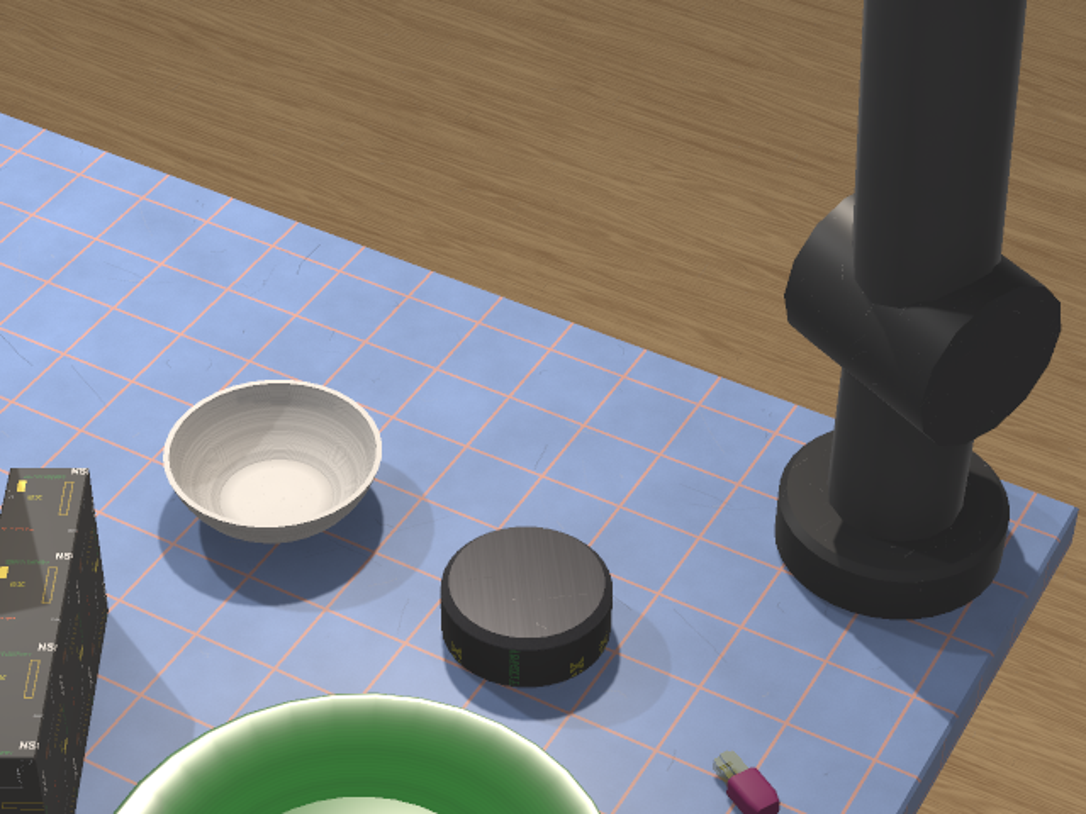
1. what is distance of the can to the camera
1253 millimeters
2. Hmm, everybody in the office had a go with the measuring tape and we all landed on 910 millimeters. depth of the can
910 millimeters
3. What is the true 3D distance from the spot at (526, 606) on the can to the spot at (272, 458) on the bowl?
142 millimeters
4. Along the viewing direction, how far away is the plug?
870 millimeters
